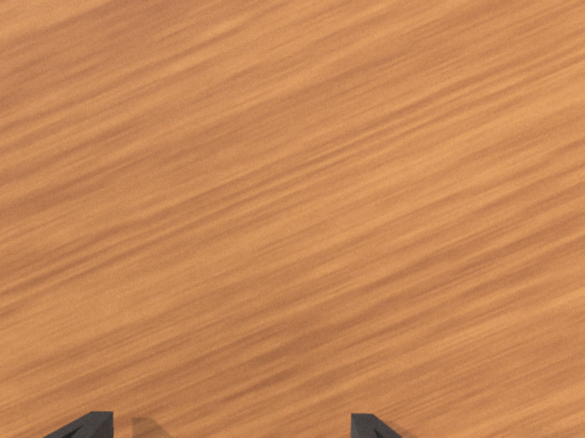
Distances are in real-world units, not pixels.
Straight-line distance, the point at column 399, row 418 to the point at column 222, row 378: 4.1 cm.
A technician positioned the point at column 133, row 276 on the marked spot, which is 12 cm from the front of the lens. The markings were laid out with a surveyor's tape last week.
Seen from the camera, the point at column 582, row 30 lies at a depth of 11.5 cm.
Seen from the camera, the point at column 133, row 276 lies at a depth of 12 cm.
